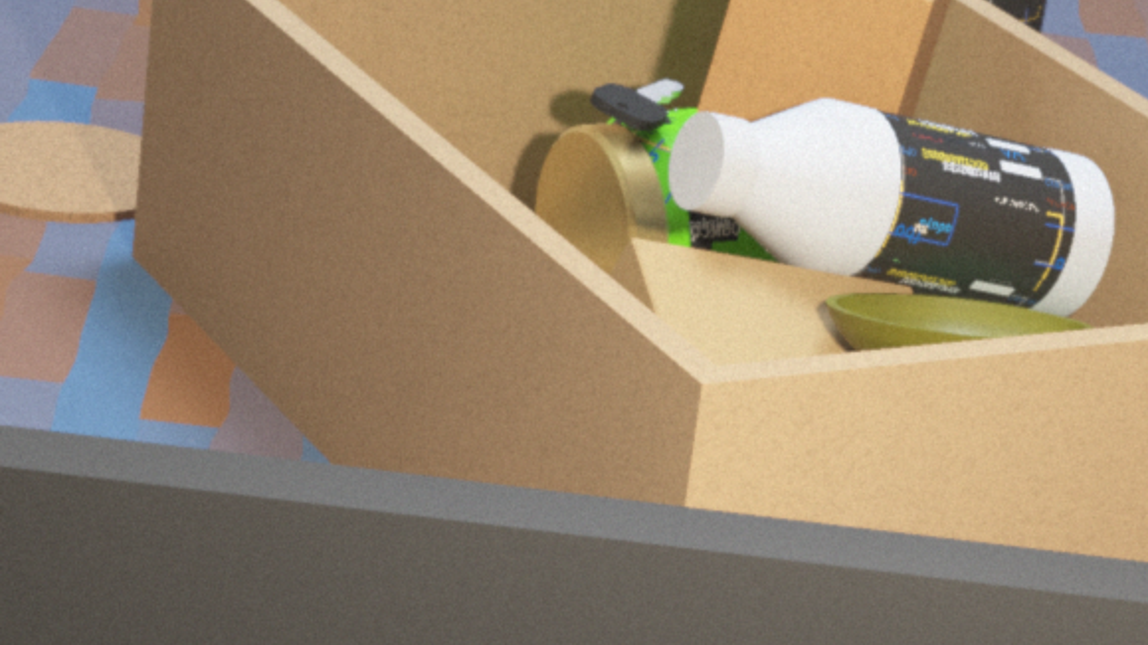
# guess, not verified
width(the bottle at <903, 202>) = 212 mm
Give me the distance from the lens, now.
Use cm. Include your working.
Physical span ≈ 5.1 cm
Opposite edges: (872, 280), (909, 118)
Span in pixels = √((909 - 872)² + (280 - 118)²) = 166 px
Focal length ≈ 3950 px
Distance from the camera = focal length × physical span / span in pixels = 3950 × 5.1 / 166 = 121.4 cm
